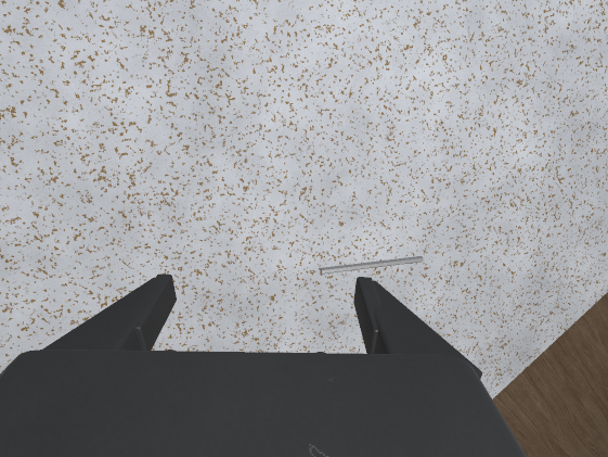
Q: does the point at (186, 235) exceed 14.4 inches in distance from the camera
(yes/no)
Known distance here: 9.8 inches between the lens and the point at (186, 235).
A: no
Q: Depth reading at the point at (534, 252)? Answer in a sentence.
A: The camera is separated from the point at (534, 252) by 13.3 inches.
